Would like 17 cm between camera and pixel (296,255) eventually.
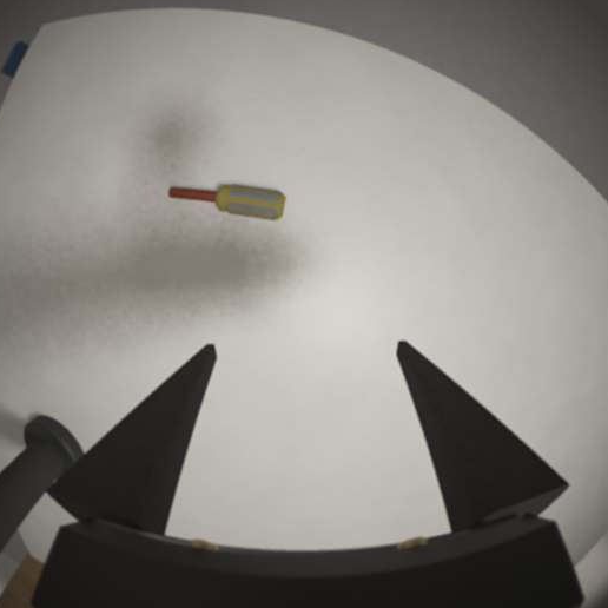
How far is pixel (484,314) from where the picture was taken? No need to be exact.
The z-distance from the camera to pixel (484,314) is 26 cm.
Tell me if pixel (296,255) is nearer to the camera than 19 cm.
No.
